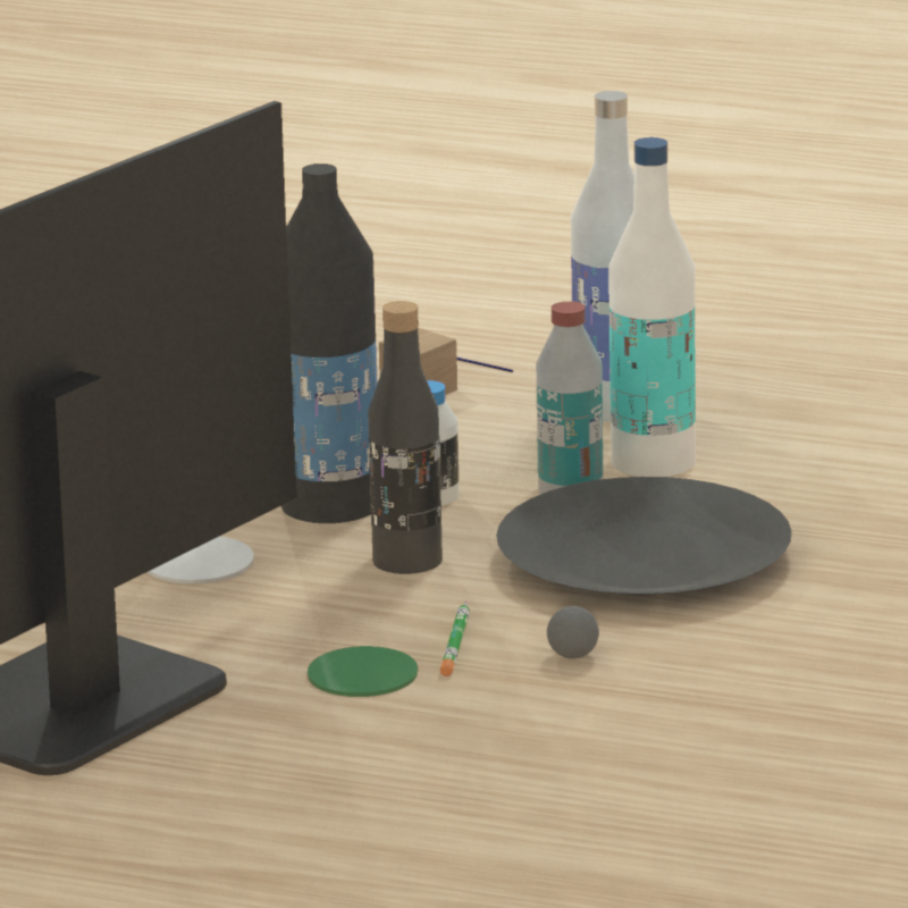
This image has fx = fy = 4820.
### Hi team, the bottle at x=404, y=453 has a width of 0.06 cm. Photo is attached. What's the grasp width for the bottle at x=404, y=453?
That 0.06 cm doesn't fit this picture. I'd estimate 0.06 m.

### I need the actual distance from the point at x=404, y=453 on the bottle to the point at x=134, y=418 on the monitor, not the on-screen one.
around 0.3 m

